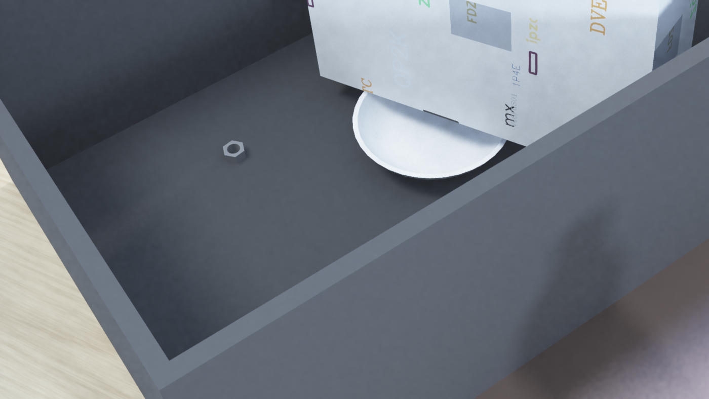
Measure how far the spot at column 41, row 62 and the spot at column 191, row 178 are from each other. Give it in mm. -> Roughly 114 mm.
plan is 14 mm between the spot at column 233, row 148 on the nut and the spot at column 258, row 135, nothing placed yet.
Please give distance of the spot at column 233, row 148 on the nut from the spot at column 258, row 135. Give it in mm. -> Roughly 20 mm.
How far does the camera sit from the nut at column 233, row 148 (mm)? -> Roughly 643 mm.
